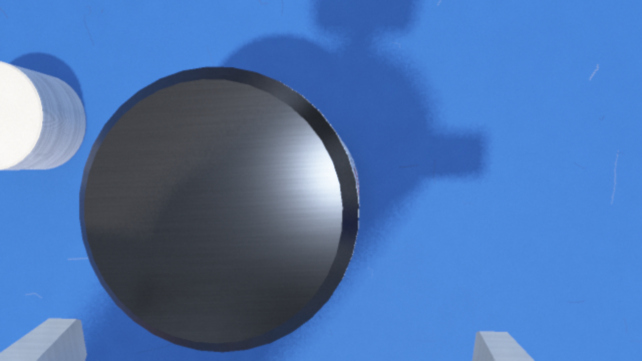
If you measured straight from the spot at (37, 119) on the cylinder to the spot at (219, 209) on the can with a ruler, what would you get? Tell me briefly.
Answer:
Around 135 mm.
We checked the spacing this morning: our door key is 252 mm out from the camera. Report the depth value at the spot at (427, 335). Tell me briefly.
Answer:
Roughly 217 mm from the viewpoint.
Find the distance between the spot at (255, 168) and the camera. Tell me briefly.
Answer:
Close to 110 mm.
